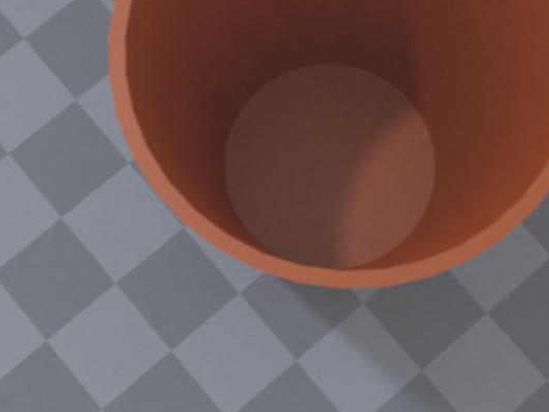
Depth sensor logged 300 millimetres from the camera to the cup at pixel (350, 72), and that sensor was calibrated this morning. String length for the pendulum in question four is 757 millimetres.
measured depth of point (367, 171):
295 millimetres
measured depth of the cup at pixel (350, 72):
300 millimetres
